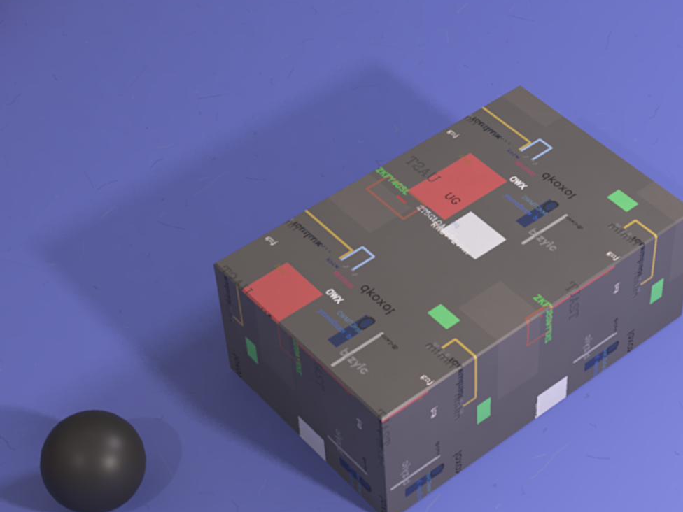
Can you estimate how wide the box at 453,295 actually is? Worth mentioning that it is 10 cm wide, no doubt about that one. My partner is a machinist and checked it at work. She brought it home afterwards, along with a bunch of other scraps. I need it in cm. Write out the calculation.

Actual size: about 10.0 cm, as given
There's nothing to calculate: the width is 10.0 cm.
